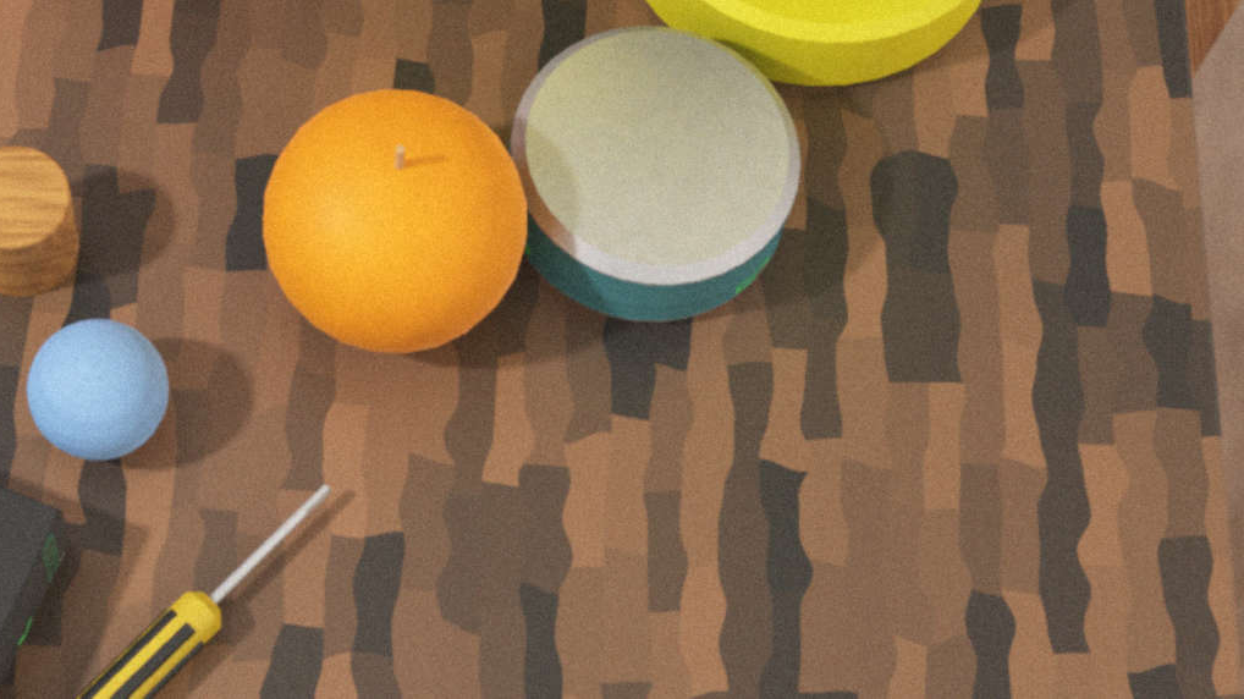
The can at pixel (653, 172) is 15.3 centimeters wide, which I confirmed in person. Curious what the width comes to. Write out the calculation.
True size = 15.3 cm (your figure)
So the width is 15.3 cm.
